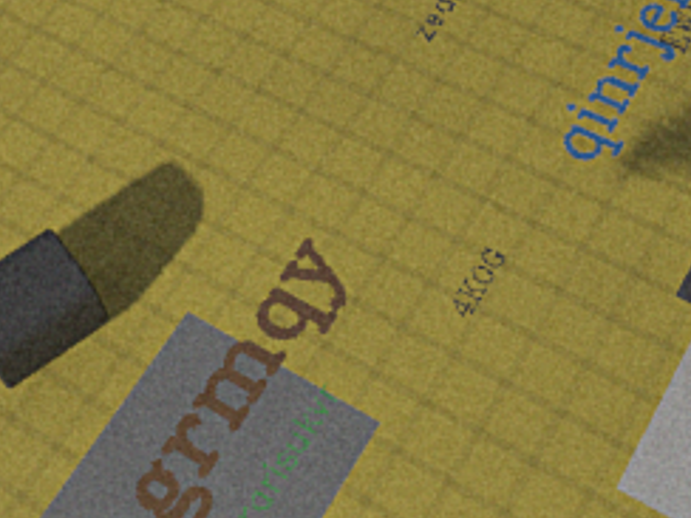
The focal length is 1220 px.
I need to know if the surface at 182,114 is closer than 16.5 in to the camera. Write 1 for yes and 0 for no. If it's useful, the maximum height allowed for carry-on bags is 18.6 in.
1
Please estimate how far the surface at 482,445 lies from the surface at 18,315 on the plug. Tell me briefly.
~4.6 in
